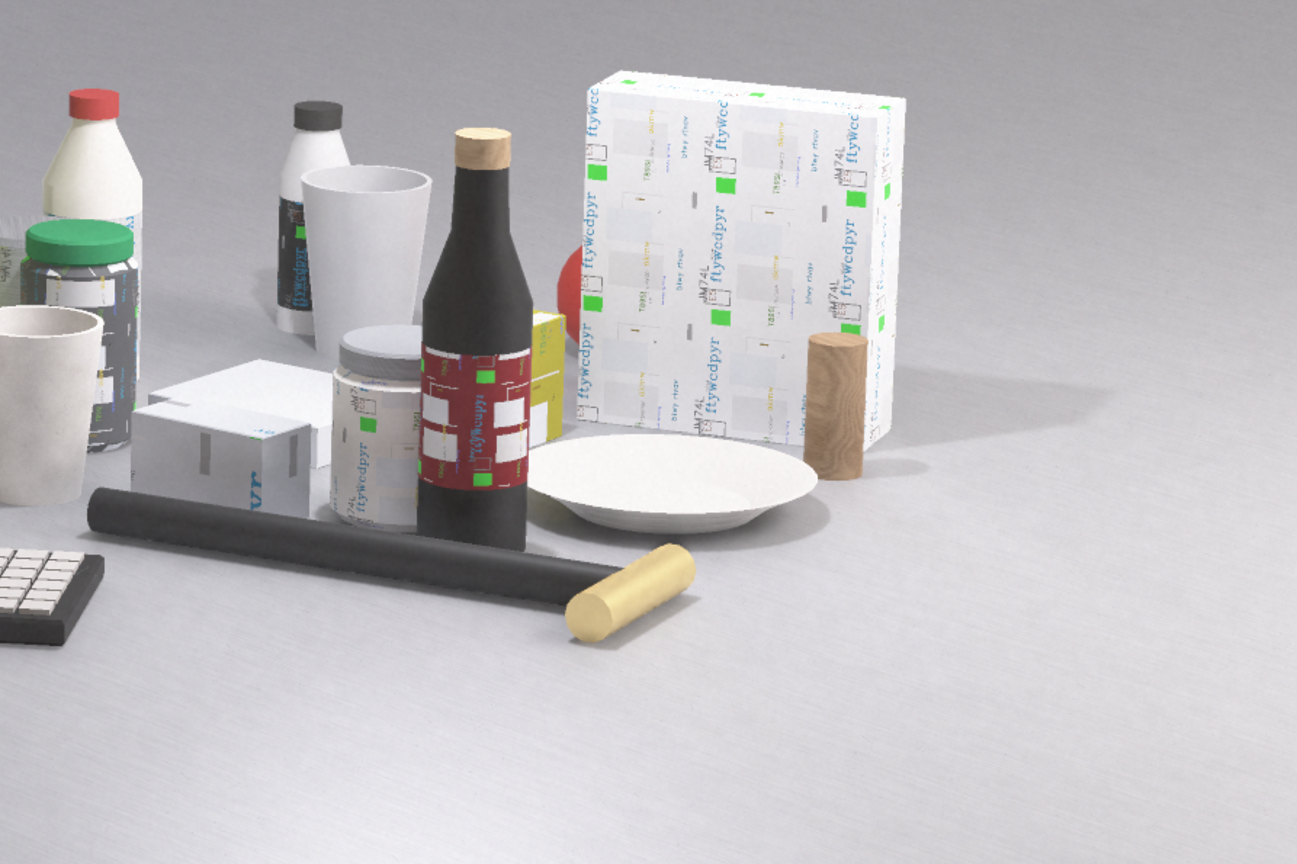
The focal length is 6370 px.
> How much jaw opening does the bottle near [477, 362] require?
6 centimeters
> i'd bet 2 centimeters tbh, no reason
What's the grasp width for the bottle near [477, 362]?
6 centimeters
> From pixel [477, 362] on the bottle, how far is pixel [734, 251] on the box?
32 centimeters
